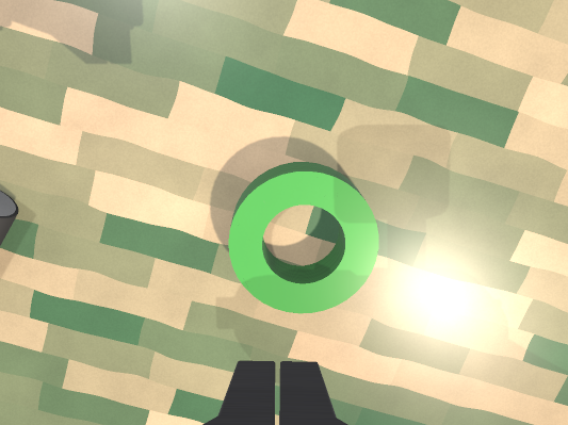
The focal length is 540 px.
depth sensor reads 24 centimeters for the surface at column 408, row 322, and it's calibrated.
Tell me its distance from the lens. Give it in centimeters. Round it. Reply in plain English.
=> 24 centimeters, as you mentioned.
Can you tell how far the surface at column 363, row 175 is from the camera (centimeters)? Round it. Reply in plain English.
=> The camera is 22 centimeters from the surface at column 363, row 175.
